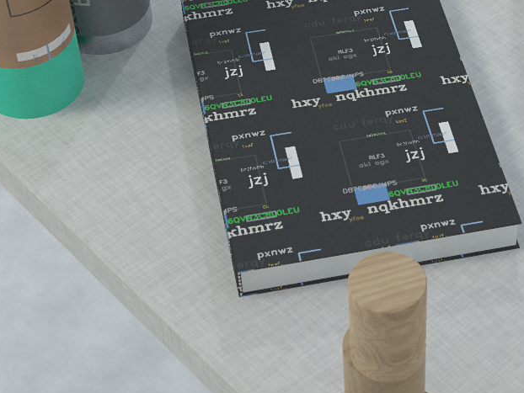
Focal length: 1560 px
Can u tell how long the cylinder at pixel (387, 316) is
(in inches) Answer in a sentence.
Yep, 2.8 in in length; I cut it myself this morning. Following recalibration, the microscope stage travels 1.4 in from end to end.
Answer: It's 2.8 in long.
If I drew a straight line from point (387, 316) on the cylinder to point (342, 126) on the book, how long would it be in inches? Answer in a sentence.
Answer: I get 11.5 in.
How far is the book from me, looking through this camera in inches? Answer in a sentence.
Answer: The camera is 41.5 in from the book.
